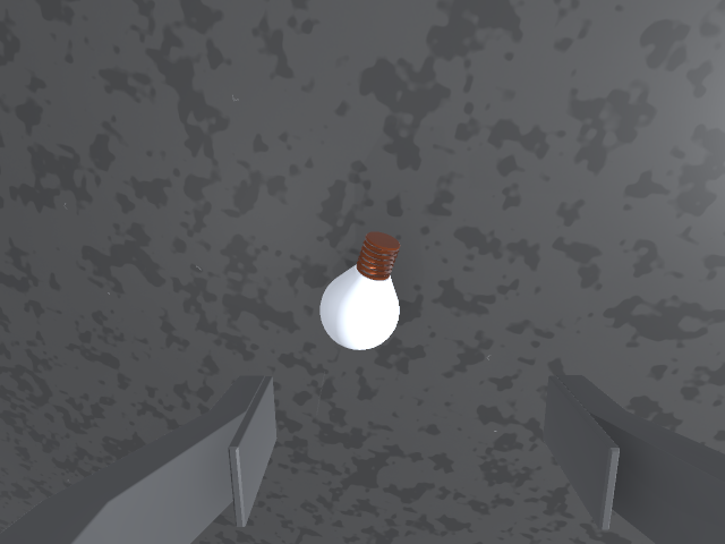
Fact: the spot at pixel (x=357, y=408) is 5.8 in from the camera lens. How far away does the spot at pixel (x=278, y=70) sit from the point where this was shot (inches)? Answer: 4.1
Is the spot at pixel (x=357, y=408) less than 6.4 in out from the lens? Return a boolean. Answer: true
